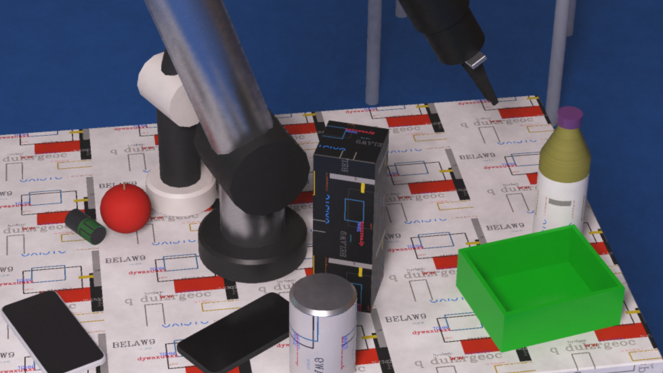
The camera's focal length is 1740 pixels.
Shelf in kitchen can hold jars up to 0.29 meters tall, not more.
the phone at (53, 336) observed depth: 1.98 meters
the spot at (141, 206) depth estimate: 2.12 meters
